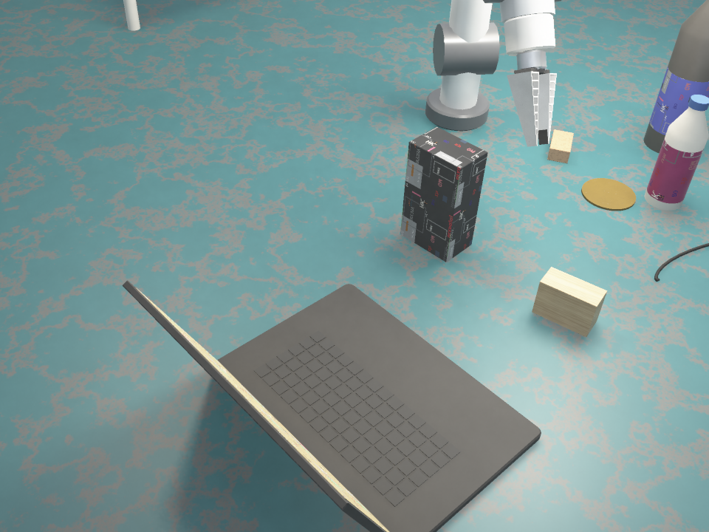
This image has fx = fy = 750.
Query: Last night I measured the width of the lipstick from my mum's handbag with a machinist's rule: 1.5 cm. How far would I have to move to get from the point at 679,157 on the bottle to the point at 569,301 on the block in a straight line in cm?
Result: 37.6
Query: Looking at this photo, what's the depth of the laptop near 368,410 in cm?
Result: 94.2
